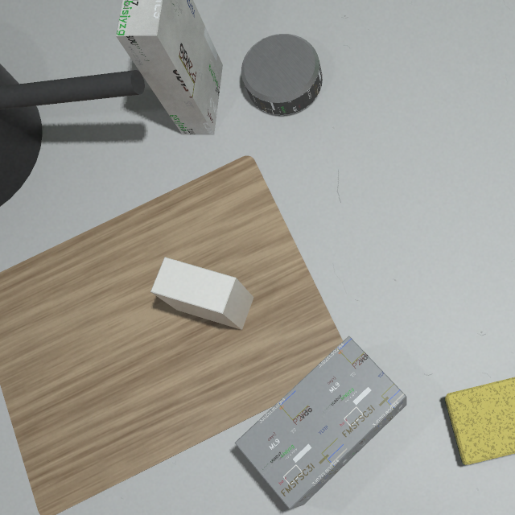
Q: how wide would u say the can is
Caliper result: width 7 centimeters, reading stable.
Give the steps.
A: Actual size ≈ 7.0 cm (given)
Answer: 7.0 cm
